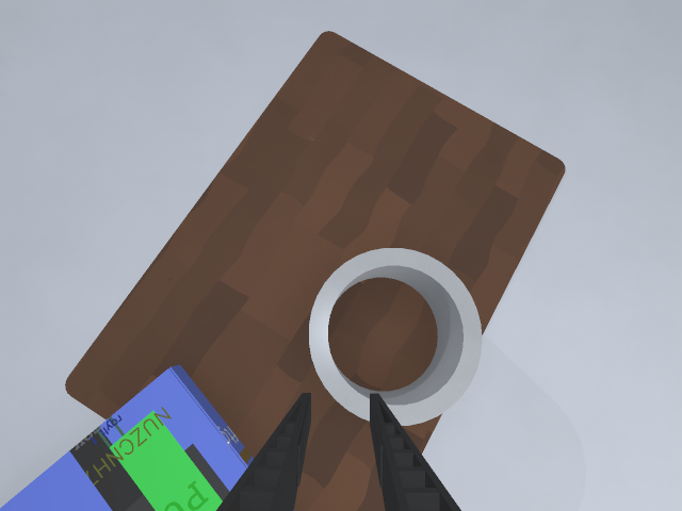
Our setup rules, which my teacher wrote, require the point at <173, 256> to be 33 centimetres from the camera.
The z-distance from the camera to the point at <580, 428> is 25.1 centimetres.
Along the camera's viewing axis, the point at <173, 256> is 25.9 centimetres out.
